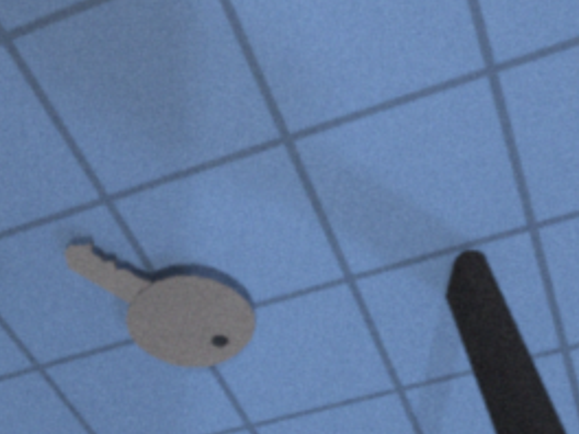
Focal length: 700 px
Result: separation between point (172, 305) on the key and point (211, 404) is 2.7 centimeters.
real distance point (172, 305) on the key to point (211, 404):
2.7 centimeters
